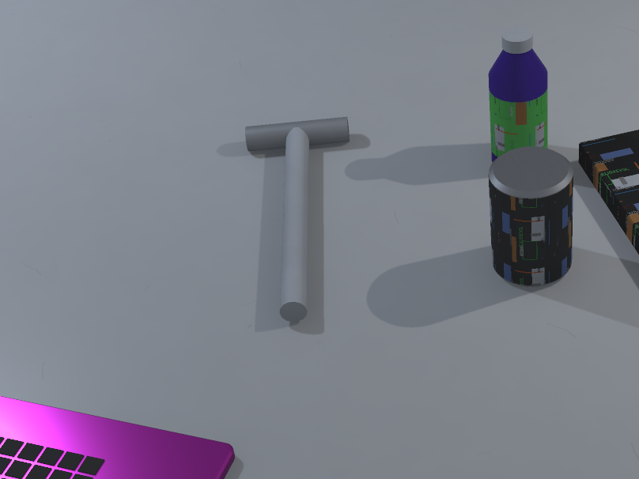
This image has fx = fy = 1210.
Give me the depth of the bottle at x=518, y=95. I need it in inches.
46 inches

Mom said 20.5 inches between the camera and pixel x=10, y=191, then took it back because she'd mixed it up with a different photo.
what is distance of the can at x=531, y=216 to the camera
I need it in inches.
40.9 inches

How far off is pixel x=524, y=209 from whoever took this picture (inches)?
40.7 inches

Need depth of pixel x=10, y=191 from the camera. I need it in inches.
51.7 inches

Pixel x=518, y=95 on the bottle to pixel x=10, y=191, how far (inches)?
21.7 inches

